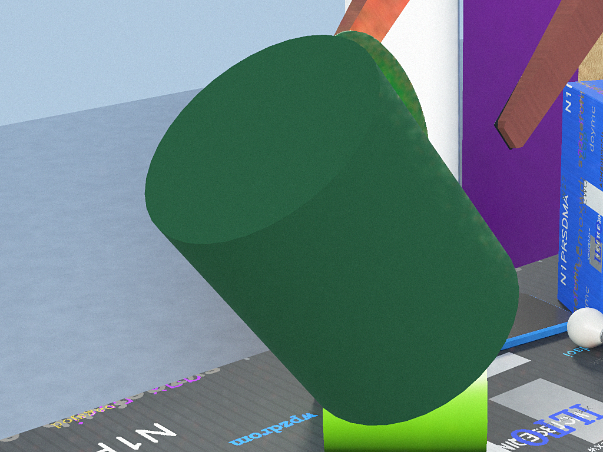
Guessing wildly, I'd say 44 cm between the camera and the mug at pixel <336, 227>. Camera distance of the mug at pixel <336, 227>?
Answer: It's 35.6 cm away.
